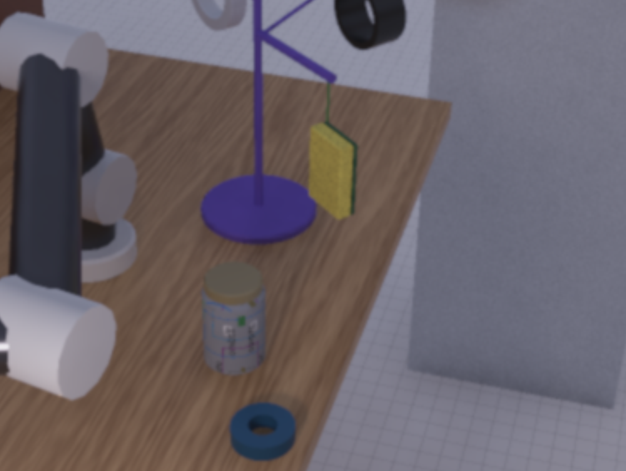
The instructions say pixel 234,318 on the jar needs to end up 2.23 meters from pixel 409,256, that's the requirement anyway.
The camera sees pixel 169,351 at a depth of 1.52 meters.
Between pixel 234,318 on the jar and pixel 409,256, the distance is 1.64 meters.
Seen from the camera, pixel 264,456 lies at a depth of 1.38 meters.
